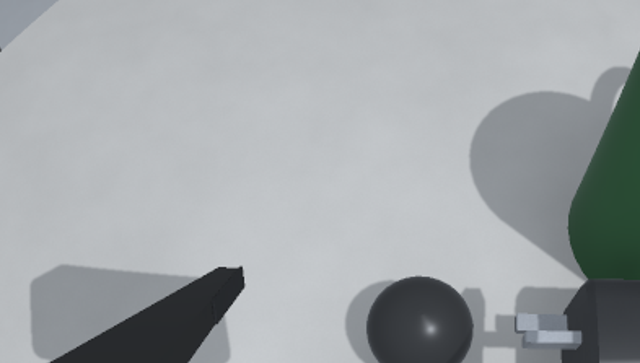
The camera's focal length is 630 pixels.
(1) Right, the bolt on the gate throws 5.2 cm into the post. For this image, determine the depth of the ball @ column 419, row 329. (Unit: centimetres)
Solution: 19.1 cm
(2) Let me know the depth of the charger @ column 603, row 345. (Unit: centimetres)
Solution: 17.2 cm
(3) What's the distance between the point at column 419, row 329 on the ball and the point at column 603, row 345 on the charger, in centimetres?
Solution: 5.7 cm
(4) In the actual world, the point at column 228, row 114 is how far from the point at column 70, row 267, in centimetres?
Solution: 9.9 cm
